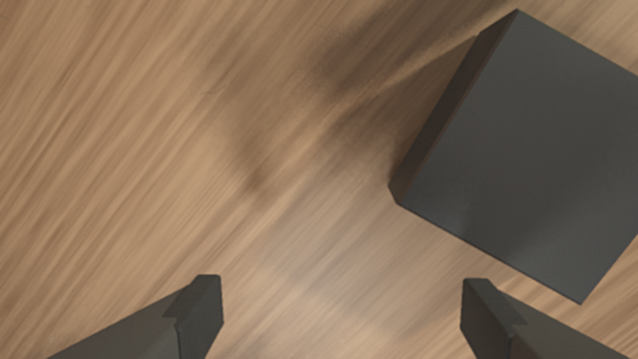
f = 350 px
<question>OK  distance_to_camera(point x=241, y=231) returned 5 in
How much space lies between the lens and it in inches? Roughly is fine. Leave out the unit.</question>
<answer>5</answer>
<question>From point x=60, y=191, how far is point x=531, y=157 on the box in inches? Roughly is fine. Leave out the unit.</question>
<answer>6</answer>
